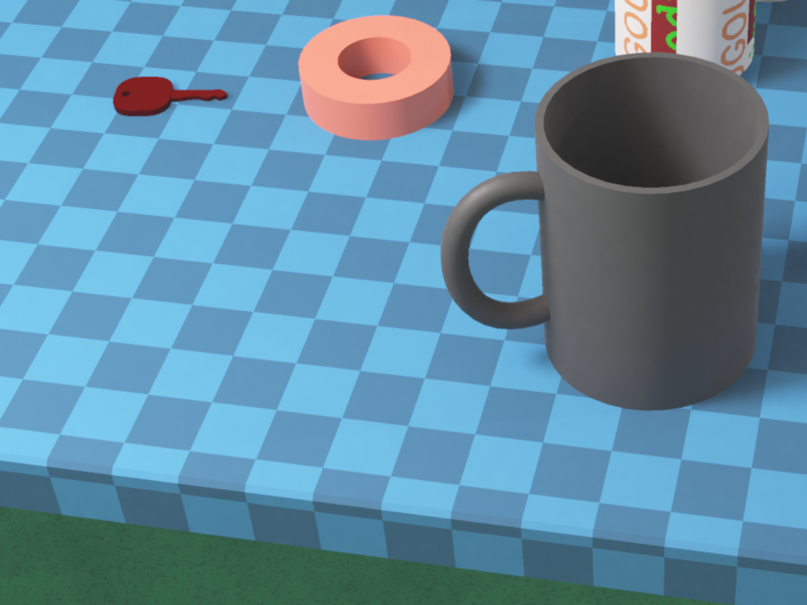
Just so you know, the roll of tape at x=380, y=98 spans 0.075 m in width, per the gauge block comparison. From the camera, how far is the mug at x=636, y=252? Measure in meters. 0.733
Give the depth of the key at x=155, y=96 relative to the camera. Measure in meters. 0.964
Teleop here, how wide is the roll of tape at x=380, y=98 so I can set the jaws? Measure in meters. 0.075
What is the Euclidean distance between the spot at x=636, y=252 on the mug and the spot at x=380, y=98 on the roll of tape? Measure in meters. 0.24
